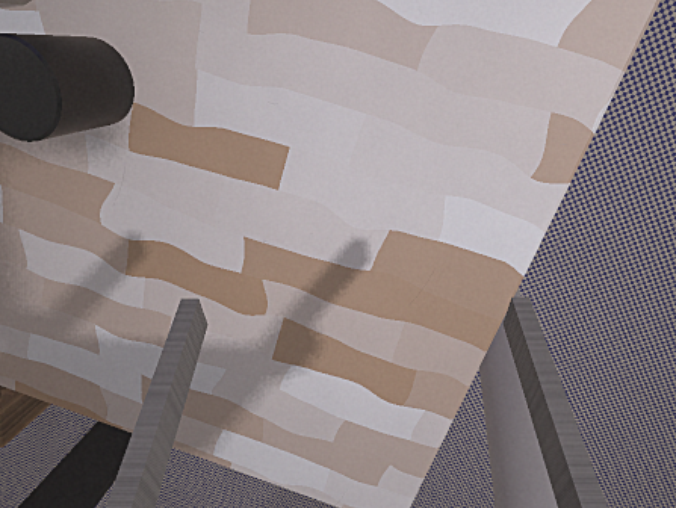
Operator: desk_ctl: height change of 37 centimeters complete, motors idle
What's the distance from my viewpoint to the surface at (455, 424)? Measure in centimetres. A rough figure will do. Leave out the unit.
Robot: 136
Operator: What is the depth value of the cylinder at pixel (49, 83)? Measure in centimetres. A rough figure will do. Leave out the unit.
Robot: 18
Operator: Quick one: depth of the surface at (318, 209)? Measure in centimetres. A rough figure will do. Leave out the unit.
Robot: 24
